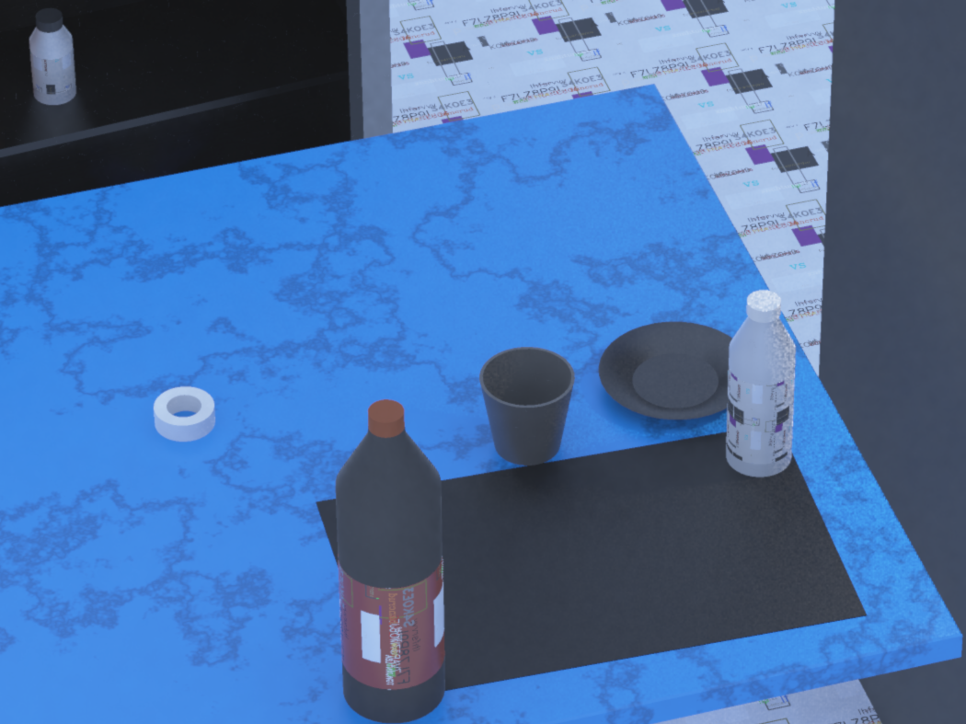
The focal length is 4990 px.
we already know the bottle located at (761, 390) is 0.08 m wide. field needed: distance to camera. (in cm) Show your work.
True span ≈ 8.0 cm, as given
Edges: (728, 382), (794, 384)
Apparent span = √((794 - 728)² + (384 - 382)²) = 66 px
Depth = focal length · true span / apparent span = 4990 · 8.0 / 66 = 604.8 cm
